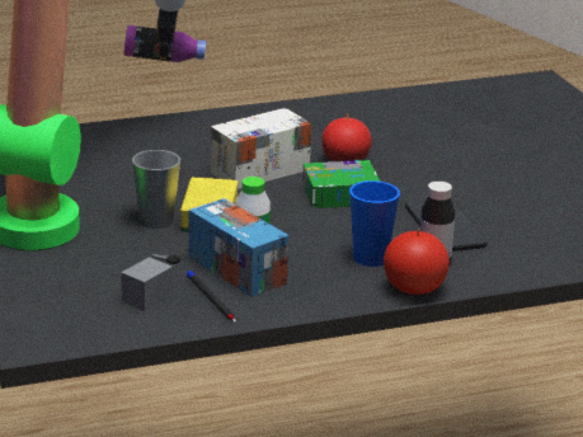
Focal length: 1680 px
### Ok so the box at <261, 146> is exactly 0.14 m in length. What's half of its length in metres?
That would be 0.07 m.

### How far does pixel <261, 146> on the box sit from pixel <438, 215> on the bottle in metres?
It comes to 0.32 m.

